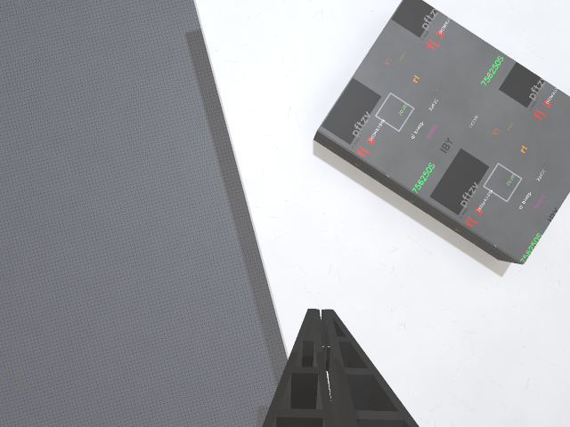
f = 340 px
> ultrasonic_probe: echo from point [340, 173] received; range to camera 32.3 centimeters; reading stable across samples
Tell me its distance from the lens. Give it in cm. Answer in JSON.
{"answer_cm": 32.3}
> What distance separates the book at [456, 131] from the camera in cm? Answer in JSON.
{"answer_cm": 29.1}
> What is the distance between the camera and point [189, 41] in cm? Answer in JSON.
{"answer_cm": 96.7}
